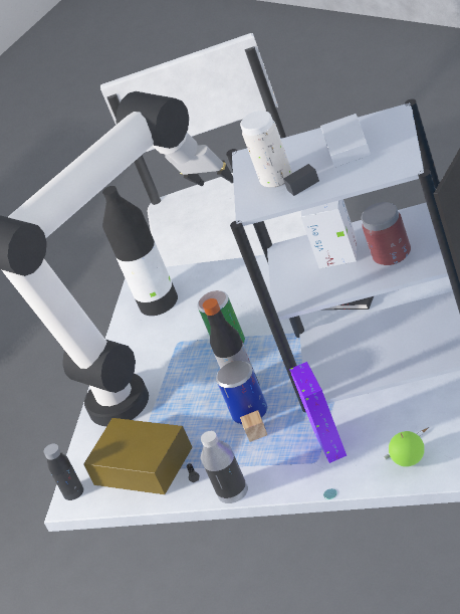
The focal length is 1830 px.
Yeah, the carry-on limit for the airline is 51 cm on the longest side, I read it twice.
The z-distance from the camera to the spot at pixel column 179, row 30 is 662 cm.
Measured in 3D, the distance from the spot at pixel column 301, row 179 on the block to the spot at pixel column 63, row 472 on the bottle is 75 cm.
